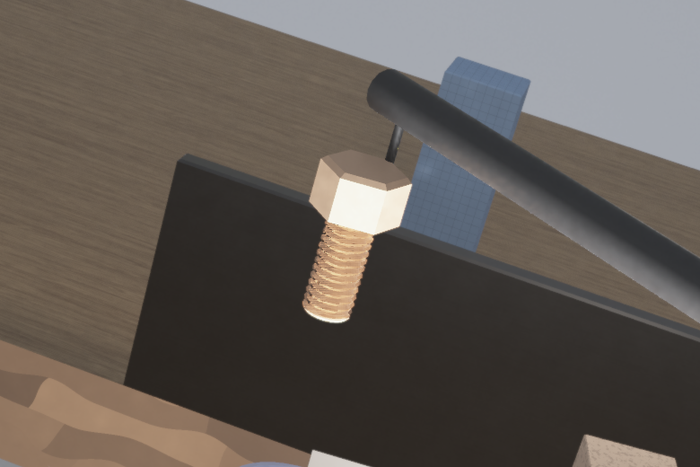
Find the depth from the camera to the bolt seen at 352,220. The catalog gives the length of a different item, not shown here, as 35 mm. Depth: 360 mm.
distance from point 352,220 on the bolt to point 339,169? About 12 mm, straight-line.
